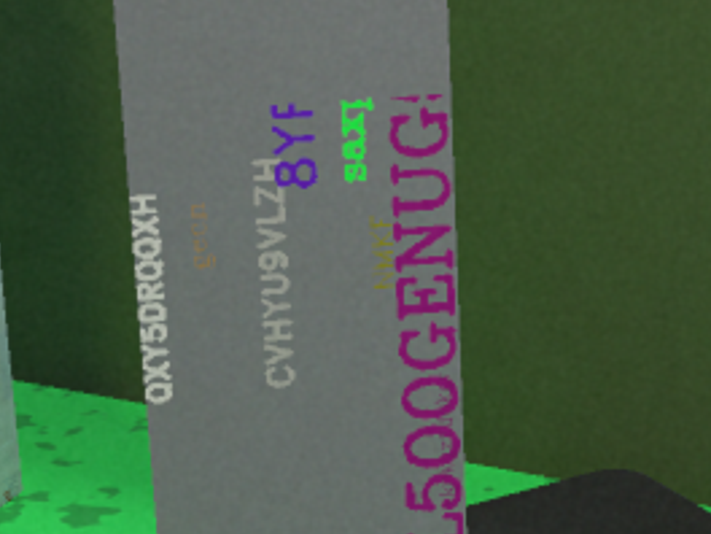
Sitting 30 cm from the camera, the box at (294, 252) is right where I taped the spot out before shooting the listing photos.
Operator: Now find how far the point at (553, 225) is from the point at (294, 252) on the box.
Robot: From the point at (294, 252) on the box to the point at (553, 225) it is 21.8 cm.
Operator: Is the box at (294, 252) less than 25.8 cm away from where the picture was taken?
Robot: Nope
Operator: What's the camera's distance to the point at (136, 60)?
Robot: Measured from the camera, the point at (136, 60) is 28.9 cm away.
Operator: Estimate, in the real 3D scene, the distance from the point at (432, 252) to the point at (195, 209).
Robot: A straight line from the point at (432, 252) to the point at (195, 209) would be 3.5 cm long.
